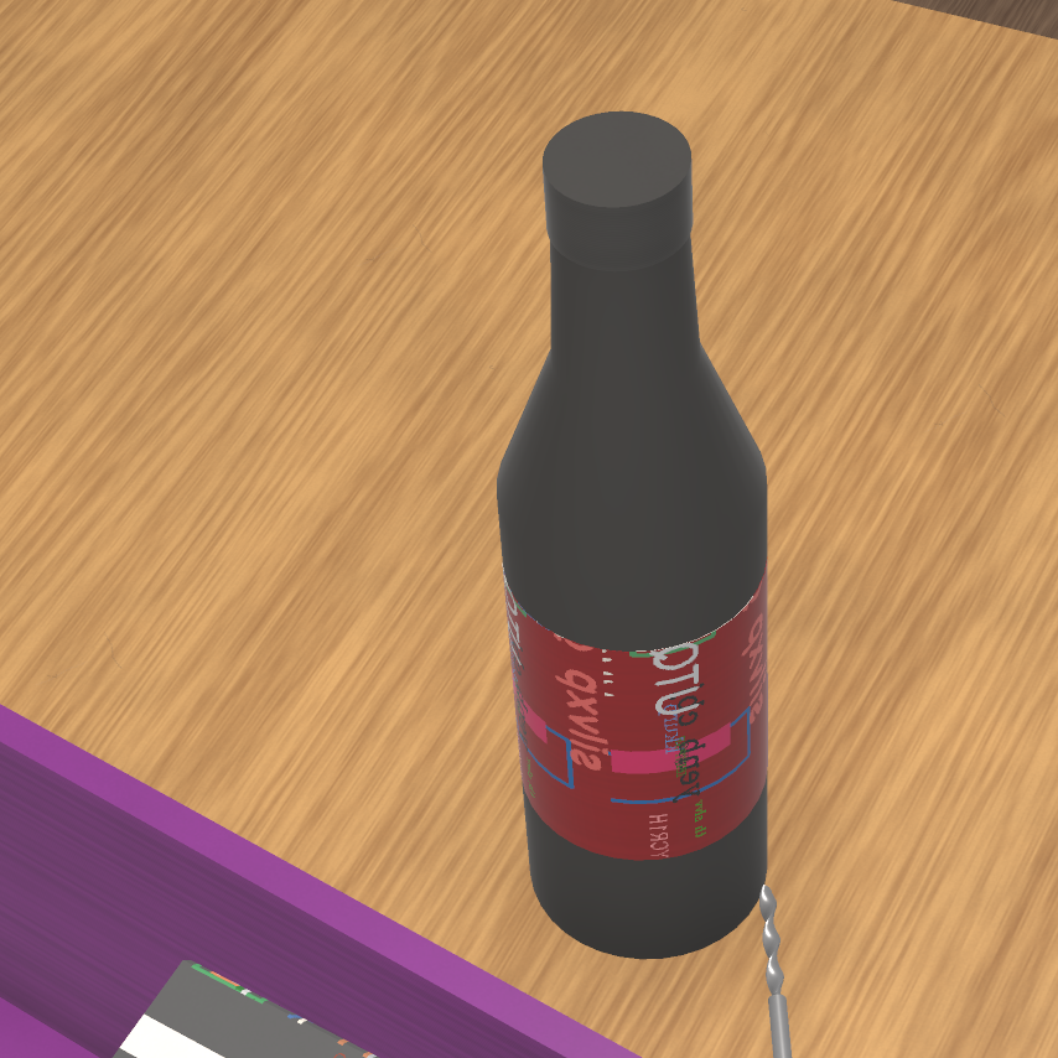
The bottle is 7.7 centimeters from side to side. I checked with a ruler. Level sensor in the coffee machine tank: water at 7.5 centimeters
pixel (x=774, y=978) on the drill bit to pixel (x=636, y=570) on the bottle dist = 18.6 centimeters
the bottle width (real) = 7.7 centimeters
